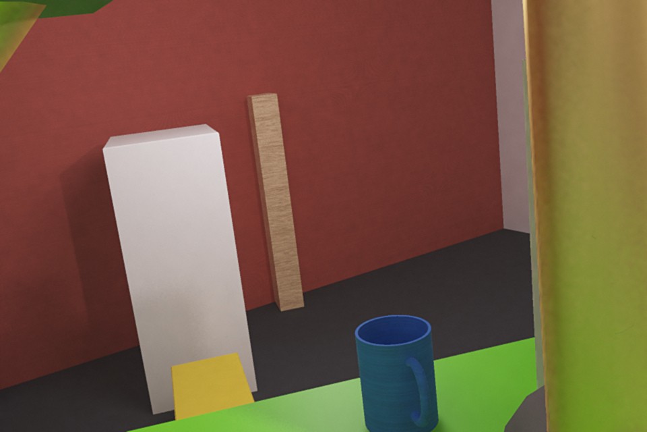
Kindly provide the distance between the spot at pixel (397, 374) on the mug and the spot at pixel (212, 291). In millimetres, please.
2129 mm
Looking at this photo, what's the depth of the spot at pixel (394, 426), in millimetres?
727 mm
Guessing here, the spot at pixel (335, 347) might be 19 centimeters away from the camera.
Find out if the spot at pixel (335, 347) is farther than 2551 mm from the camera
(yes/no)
yes
